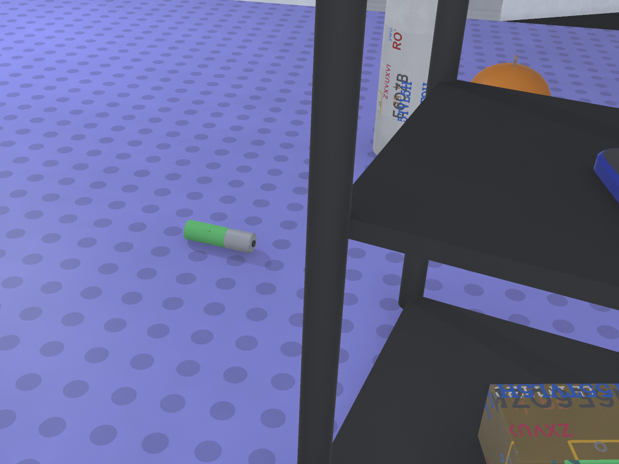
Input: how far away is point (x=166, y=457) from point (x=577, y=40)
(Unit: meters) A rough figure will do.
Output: about 0.84 m
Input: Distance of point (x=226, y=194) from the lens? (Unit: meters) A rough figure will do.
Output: about 0.56 m
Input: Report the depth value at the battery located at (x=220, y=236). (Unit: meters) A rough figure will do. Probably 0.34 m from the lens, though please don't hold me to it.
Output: about 0.48 m
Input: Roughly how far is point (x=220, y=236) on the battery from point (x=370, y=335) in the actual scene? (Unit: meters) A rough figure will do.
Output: about 0.13 m
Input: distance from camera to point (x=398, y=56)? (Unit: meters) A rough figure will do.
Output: about 0.57 m
